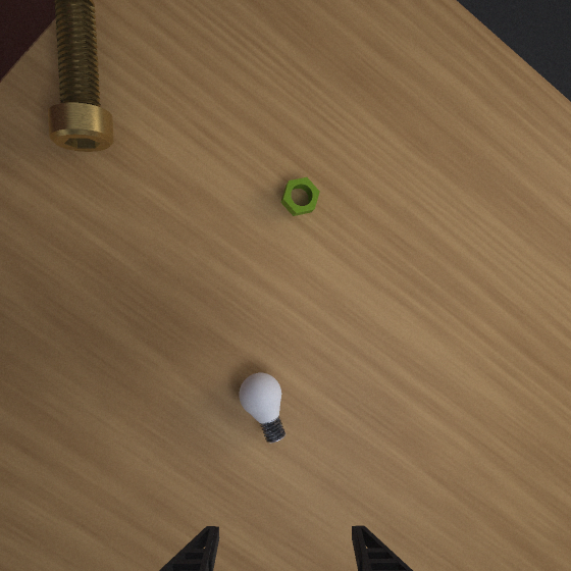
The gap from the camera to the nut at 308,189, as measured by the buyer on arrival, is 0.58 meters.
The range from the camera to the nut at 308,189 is 0.58 meters.
